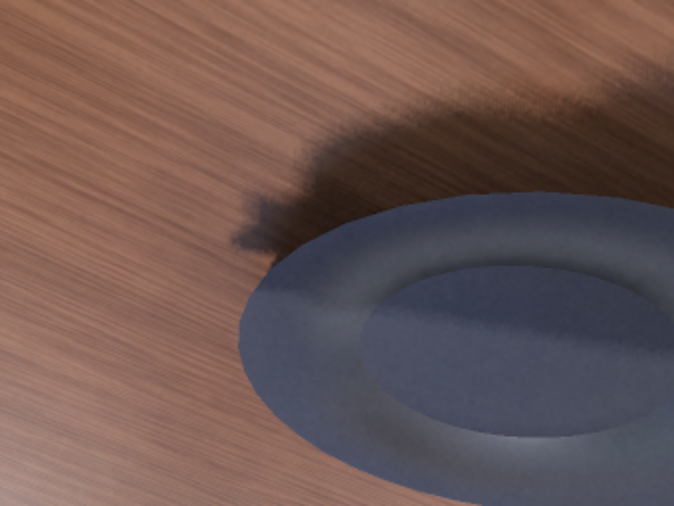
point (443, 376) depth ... 19.4cm
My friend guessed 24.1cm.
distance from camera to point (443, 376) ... 19.4cm
